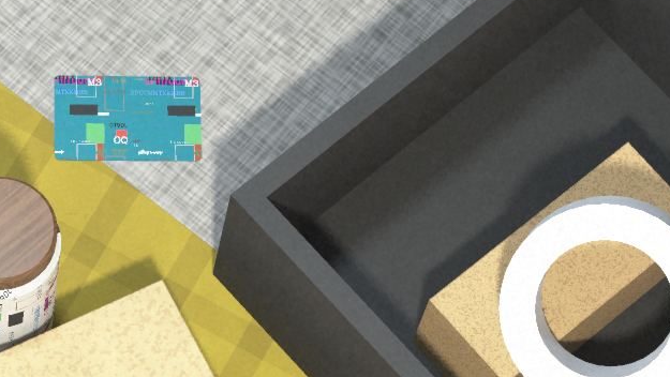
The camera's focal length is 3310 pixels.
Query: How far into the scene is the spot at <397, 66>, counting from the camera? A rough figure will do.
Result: 1.8 m
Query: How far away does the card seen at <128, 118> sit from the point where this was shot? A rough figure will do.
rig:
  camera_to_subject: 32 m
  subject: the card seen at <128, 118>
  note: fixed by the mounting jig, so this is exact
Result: That 32 m doesn't fit this picture. I'd estimate 1.9 m.
